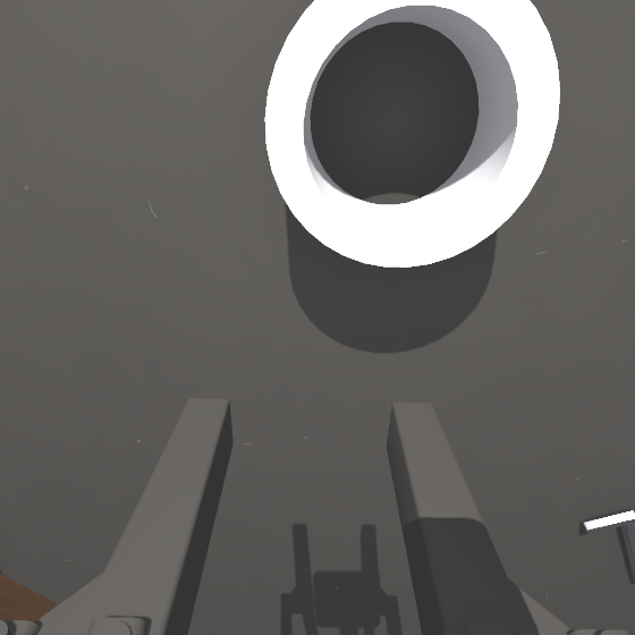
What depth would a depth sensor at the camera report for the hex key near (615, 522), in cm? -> 31.1 cm
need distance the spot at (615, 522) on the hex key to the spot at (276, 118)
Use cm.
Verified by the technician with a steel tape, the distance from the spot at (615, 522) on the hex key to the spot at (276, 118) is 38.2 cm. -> 38.2 cm
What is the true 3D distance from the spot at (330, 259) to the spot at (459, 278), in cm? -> 7.7 cm
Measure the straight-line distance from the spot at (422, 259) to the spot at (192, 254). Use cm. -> 13.5 cm
